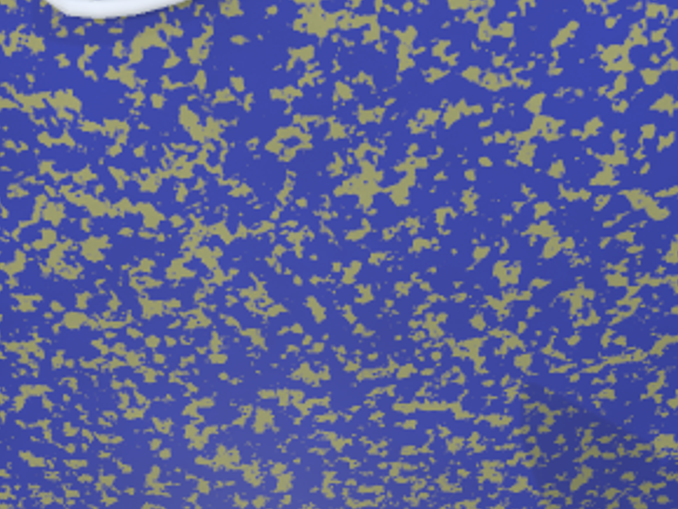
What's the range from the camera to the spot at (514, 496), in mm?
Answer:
457 mm.
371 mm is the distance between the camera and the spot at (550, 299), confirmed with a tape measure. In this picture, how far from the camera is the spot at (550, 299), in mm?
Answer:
371 mm.
